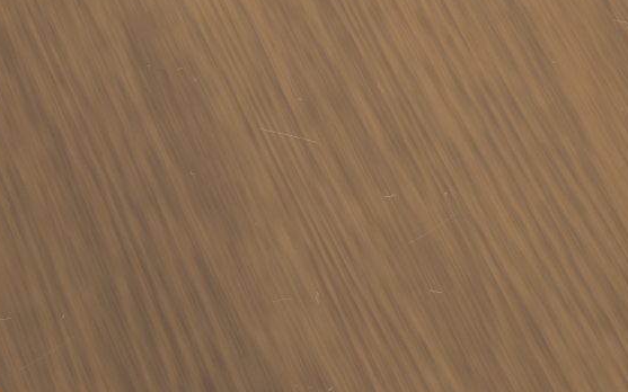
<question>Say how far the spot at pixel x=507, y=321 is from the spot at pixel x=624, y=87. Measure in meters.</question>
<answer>0.23 m</answer>
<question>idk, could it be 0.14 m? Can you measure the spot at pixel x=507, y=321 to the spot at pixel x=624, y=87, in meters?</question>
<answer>0.23 m</answer>
